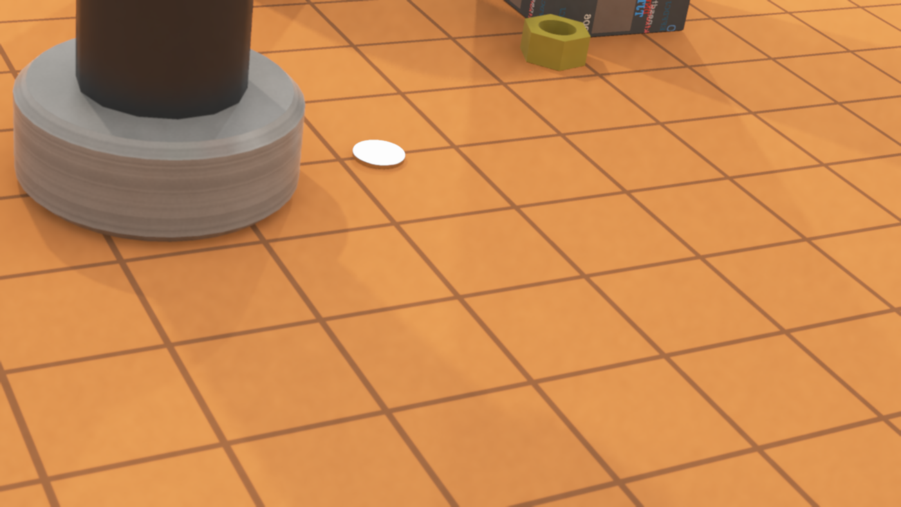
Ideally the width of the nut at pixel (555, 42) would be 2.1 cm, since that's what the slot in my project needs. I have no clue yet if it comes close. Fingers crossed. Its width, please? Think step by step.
Distance from the camera ≈ 62.5 cm
Endpoints: (522, 36), (587, 49)
Span in the image = √((587 - 522)² + (49 - 36)²) = 66 px
Focal length ≈ 1490 px
Actual span = distance from the camera · span in the image / focal length = 62.5 · 66 / 1490 = 2.8 cm
